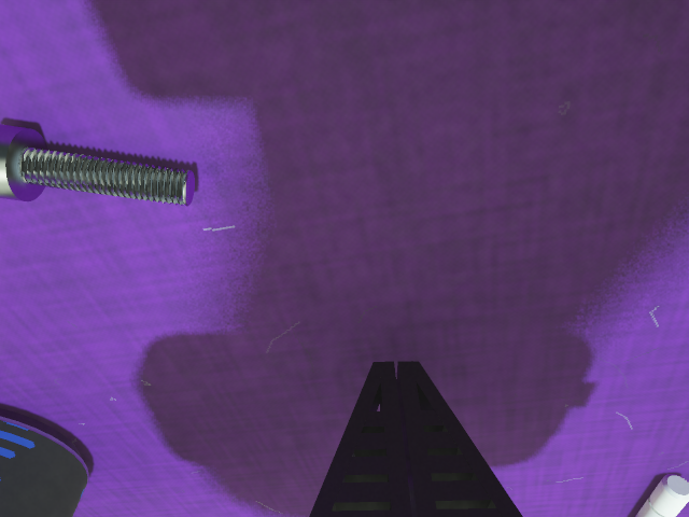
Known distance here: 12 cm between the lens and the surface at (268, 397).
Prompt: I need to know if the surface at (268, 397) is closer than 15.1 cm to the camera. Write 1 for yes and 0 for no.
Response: 1

